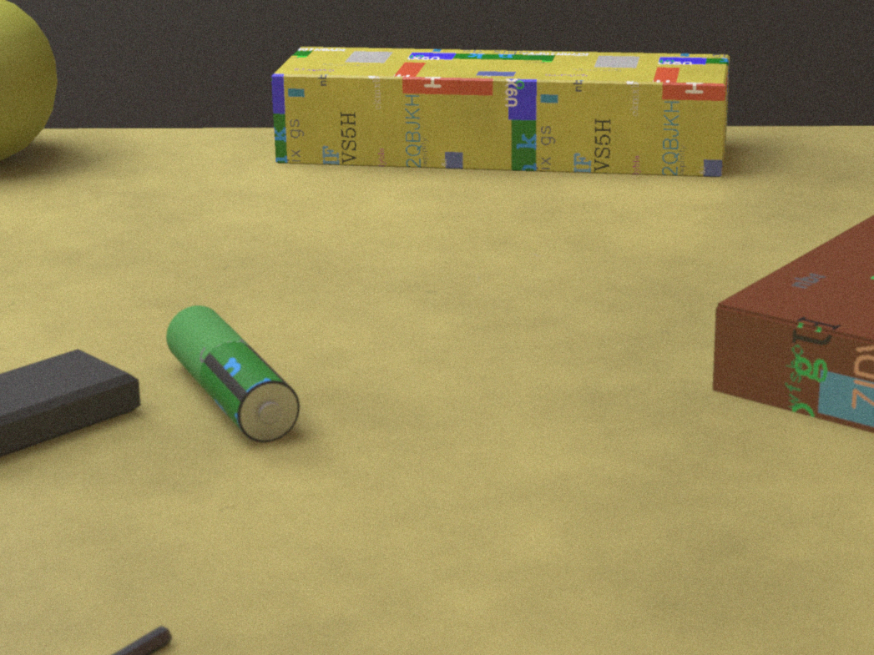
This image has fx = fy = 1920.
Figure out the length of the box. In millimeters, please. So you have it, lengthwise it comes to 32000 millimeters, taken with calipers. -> About 177 millimeters, going by the photo. Is 32000 millimeters a typo?
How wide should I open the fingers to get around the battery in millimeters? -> 18 millimeters
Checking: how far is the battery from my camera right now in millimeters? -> 531 millimeters
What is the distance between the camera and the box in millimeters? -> 748 millimeters
